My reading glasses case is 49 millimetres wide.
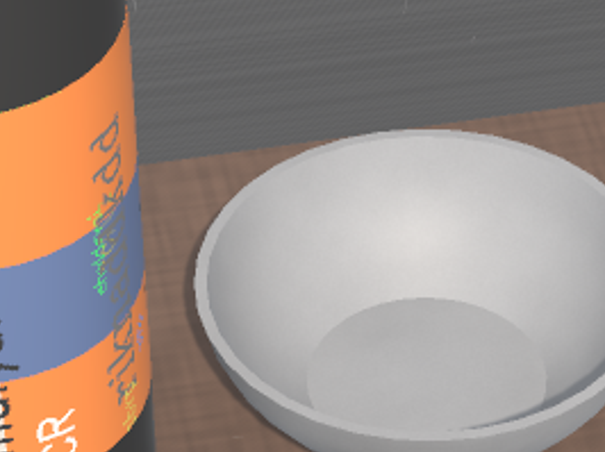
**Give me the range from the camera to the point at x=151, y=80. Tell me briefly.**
The depth of the point at x=151, y=80 is 1172 millimetres.

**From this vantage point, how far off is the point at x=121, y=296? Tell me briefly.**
Seen from the camera, the point at x=121, y=296 lies at a depth of 750 millimetres.

